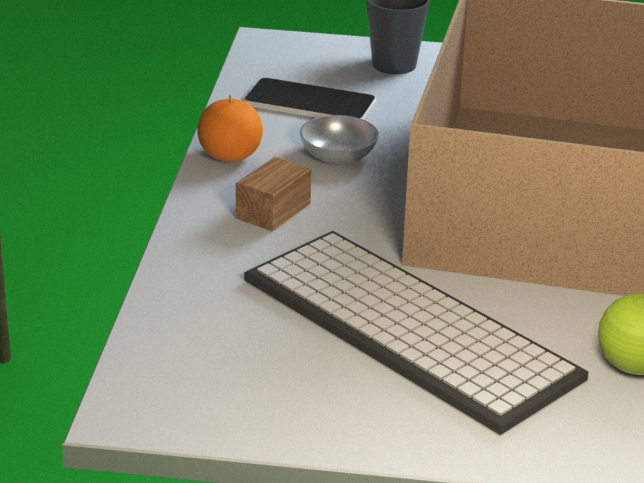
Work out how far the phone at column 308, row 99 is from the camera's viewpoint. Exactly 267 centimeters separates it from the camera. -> 267 centimeters
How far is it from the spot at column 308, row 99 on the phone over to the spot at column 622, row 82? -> About 51 centimeters
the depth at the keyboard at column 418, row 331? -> About 208 centimeters
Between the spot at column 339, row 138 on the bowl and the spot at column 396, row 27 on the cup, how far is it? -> About 28 centimeters
